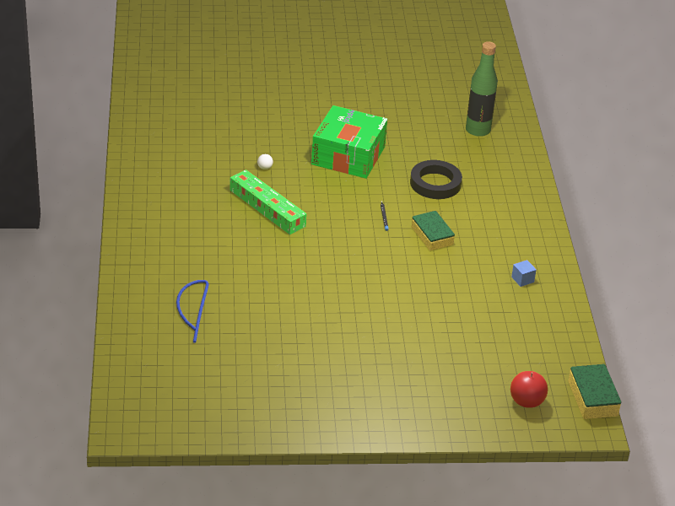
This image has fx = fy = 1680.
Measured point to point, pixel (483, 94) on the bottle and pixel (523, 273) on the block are 0.5 m apart.
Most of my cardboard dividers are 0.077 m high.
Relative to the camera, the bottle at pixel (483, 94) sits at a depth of 3.9 m.
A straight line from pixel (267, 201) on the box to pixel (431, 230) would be 0.4 m long.
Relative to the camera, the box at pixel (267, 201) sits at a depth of 3.6 m.
